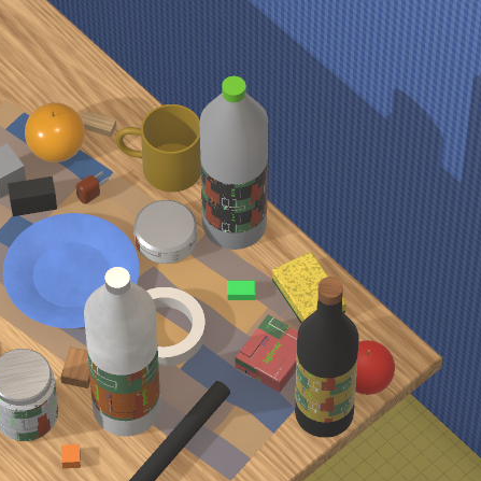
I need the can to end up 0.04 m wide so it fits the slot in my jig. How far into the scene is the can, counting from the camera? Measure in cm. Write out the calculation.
True span ~ 8.2 cm
Edges: (135, 231), (196, 231)
Span in the image = 196 - 135 = 61 px
Focal length ~ 2680 px
Depth = focal length * true span / span in the image = 2680 * 8.2 / 61 = 360.3 cm
